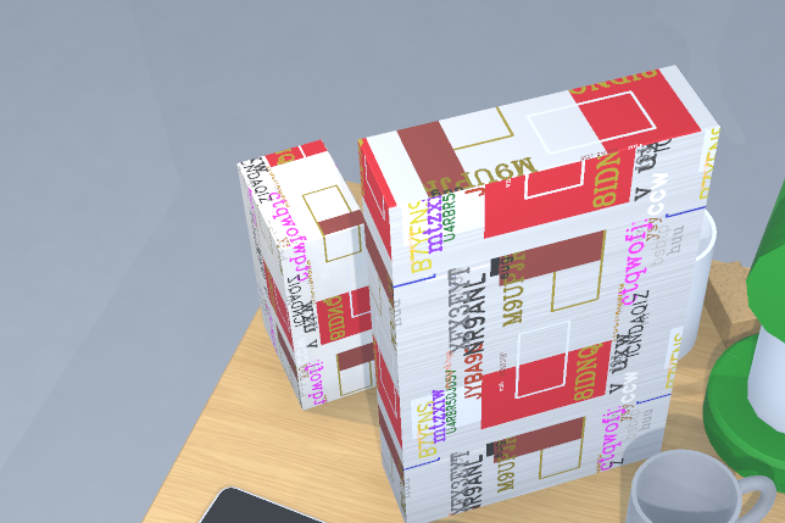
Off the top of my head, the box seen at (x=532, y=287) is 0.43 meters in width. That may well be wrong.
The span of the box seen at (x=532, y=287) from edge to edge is 0.205 meters.
